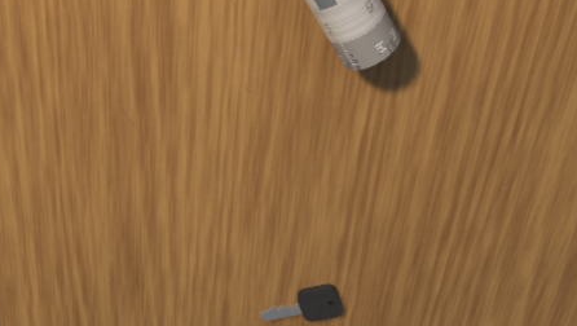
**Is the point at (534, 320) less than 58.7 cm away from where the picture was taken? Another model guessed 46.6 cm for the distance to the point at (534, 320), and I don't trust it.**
Yes.

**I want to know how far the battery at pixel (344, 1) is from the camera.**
30.7 cm.

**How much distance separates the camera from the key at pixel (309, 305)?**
42.9 cm.

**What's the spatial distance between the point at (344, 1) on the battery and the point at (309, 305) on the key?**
18.4 cm.

